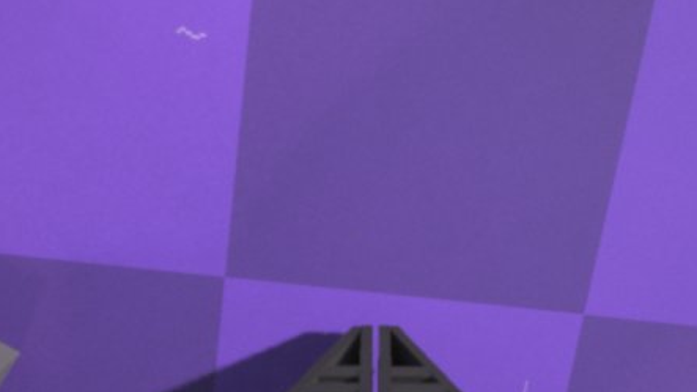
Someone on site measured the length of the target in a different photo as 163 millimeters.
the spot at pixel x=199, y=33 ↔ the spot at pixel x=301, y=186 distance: 24 millimeters
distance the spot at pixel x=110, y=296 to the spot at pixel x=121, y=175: 18 millimeters
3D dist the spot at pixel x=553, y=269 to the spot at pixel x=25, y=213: 77 millimeters
